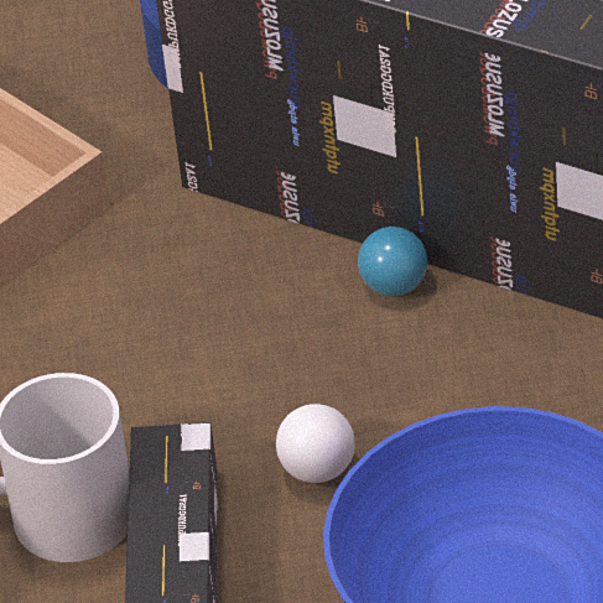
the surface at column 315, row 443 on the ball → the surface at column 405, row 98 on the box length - 0.2m
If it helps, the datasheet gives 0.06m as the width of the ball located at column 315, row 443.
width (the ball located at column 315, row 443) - 0.06m
